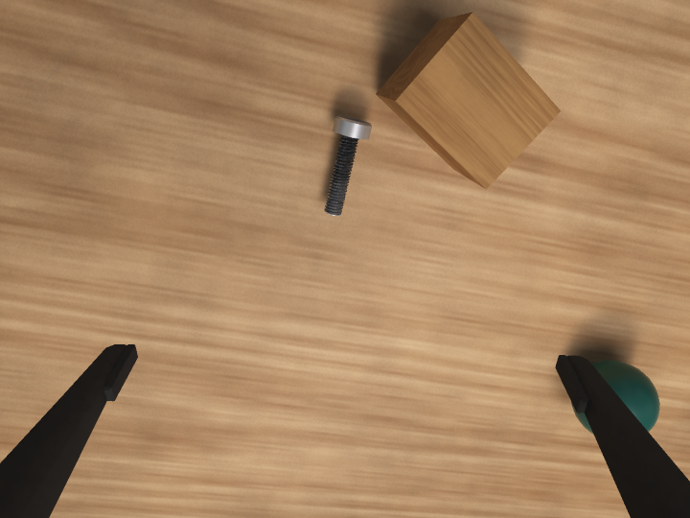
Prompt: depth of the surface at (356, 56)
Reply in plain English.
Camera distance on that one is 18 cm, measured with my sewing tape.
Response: The camera sees the surface at (356, 56) at a depth of 18 cm.

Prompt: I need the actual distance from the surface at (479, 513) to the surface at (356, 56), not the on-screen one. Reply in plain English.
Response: Measured point to point, the surface at (479, 513) and the surface at (356, 56) are 22.2 cm apart.

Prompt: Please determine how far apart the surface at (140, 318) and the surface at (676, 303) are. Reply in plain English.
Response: The Euclidean distance from the surface at (140, 318) to the surface at (676, 303) measures 22.7 cm.

